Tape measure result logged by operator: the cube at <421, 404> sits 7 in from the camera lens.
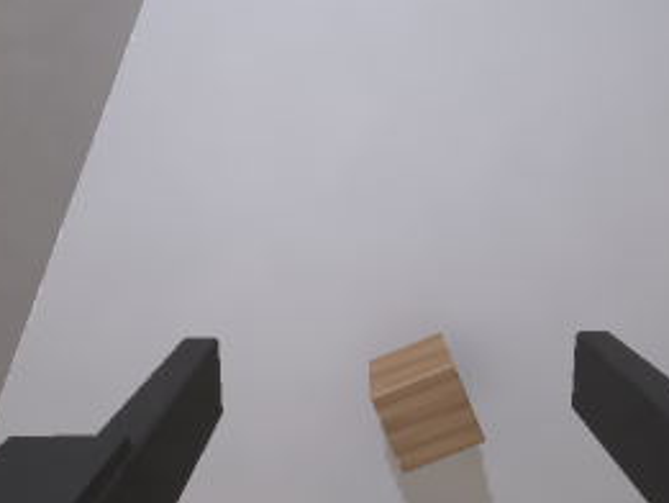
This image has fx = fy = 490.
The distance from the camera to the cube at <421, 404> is 7 in.
